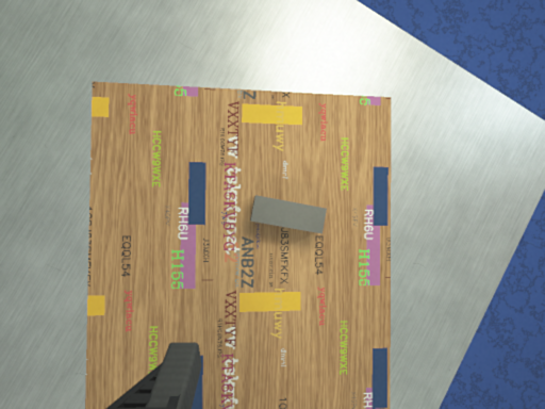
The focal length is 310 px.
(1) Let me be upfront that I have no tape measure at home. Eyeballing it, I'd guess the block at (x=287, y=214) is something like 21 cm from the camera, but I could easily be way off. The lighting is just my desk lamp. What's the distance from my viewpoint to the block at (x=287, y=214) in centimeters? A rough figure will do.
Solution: Close to 37 cm.
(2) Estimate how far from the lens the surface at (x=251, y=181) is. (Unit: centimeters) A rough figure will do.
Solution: Roughly 40 cm from the viewpoint.
